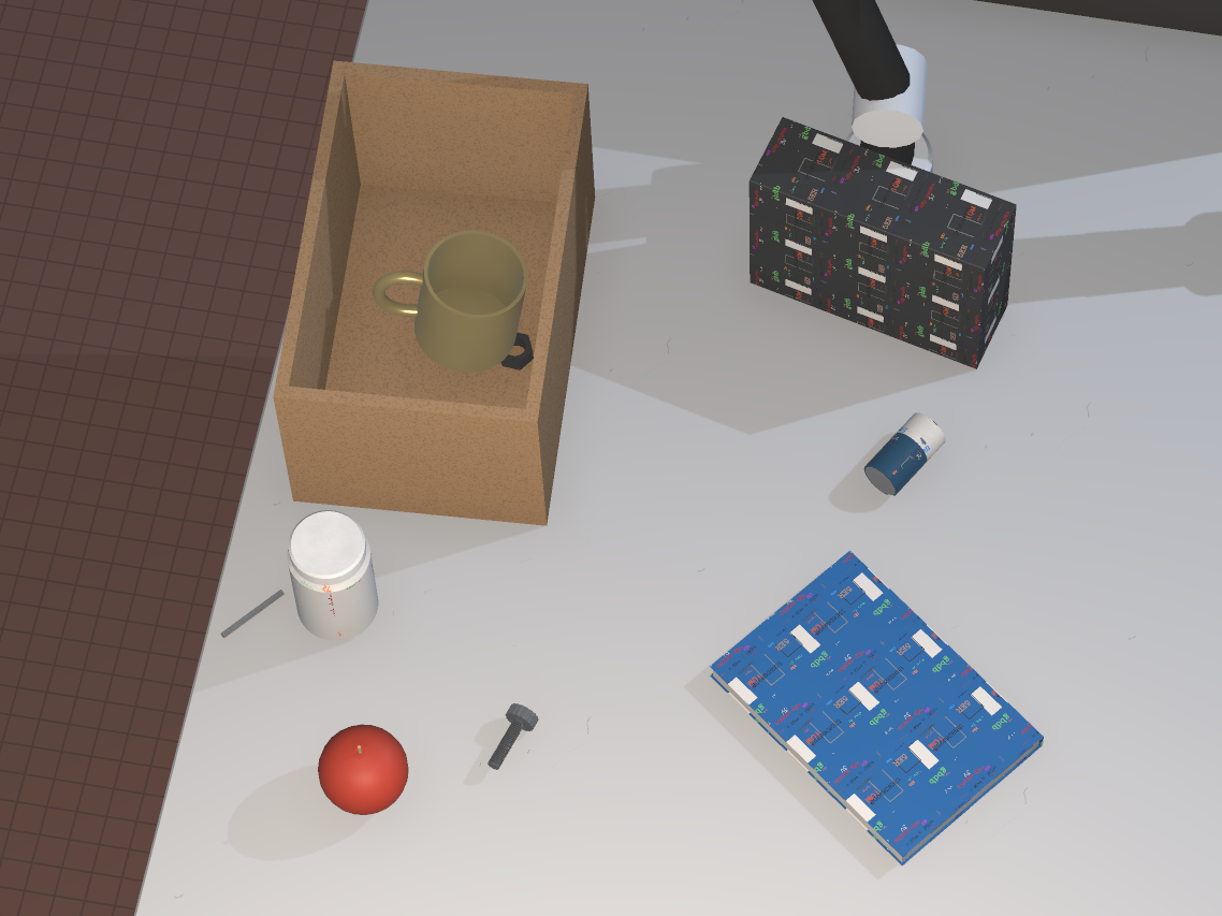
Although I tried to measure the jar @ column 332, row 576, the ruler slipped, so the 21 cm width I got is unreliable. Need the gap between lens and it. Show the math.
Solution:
True size ≈ 6.1 cm
Endpoints: (292, 582), (372, 568)
Apparent size = √((372 - 292)² + (582 - 568)²) = 81 px
Focal length ≈ 4760 px
Distance = focal length · true size / apparent size = 4760 · 6.1 / 81 = 358.5 cm
